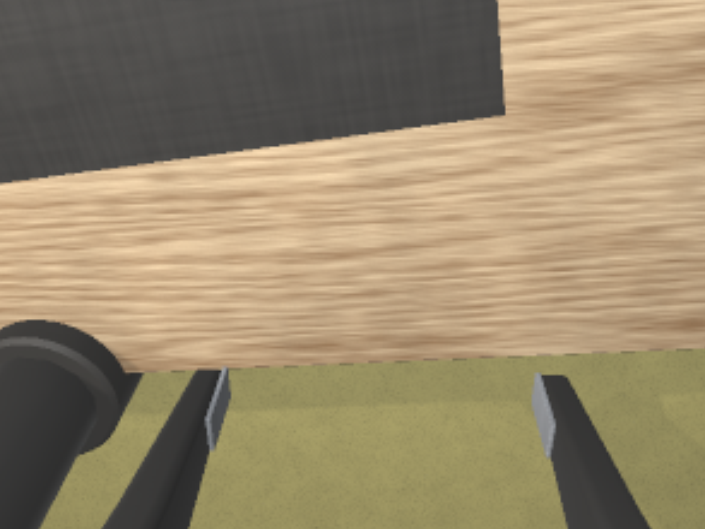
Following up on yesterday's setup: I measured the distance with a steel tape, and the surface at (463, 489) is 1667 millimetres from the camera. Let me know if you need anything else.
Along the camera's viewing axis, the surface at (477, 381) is 1506 millimetres out.
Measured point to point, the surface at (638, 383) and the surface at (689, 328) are 1123 millimetres apart.
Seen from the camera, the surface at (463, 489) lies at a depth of 1667 millimetres.
